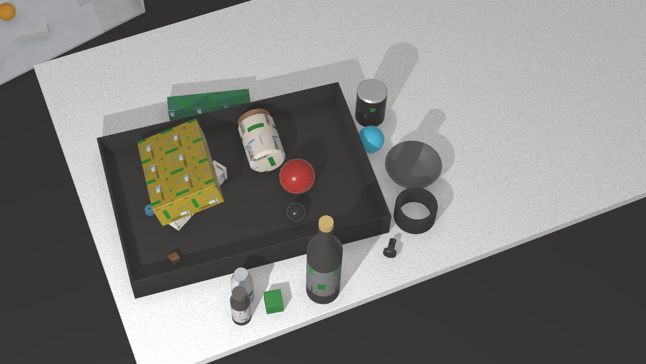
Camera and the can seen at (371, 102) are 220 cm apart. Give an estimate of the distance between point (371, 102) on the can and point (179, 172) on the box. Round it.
44 cm.

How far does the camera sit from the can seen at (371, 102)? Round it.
220 cm.

